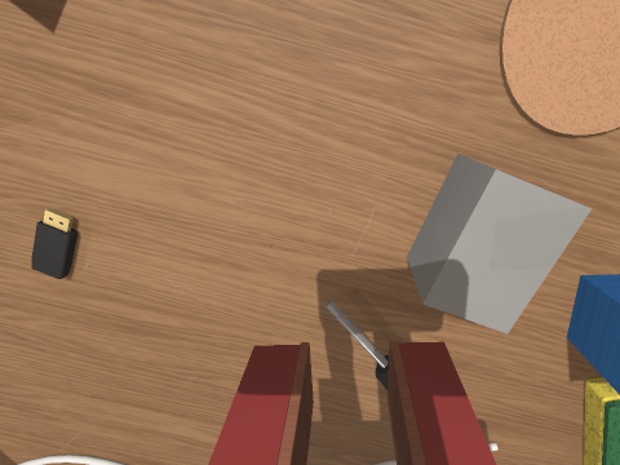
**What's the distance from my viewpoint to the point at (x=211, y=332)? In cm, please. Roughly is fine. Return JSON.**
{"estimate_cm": 24}

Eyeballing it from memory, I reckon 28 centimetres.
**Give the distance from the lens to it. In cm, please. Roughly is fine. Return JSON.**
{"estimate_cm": 24}

